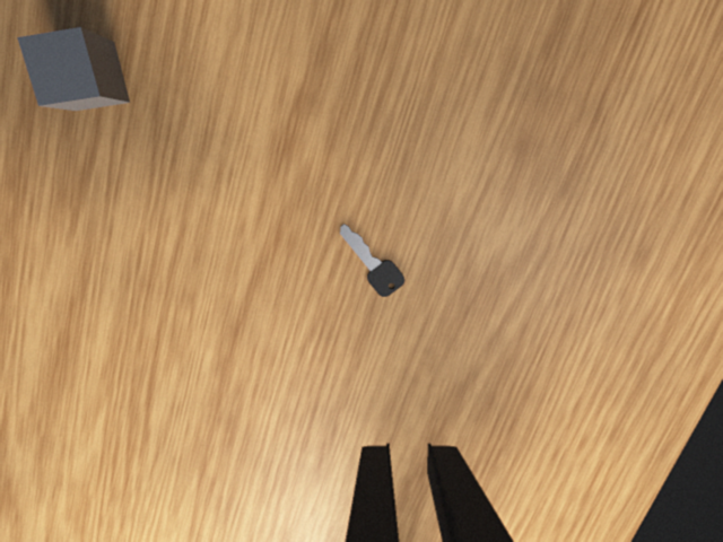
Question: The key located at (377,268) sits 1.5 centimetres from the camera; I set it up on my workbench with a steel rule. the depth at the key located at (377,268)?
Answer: I think there's been a mix-up: it looks like 27.9 centimetres, not 1.5 centimetres.

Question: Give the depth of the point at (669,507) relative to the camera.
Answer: 118.4 centimetres

